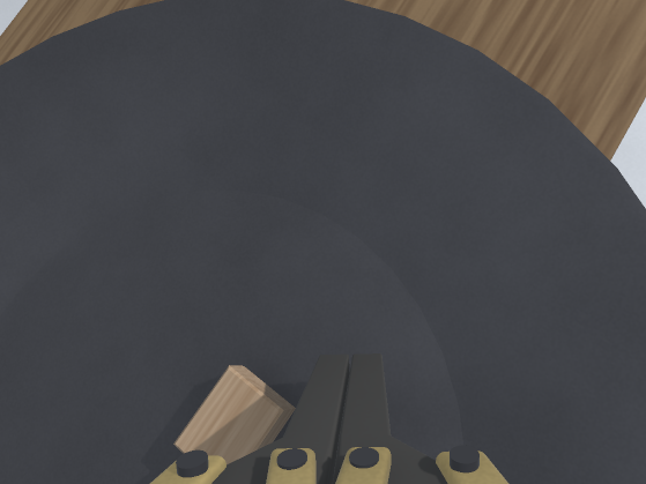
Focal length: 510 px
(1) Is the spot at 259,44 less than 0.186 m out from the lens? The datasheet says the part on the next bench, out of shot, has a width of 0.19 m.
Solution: Yep.
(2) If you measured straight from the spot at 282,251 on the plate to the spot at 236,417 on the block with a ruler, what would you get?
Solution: About 0.045 m.
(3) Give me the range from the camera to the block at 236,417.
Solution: About 0.128 m.
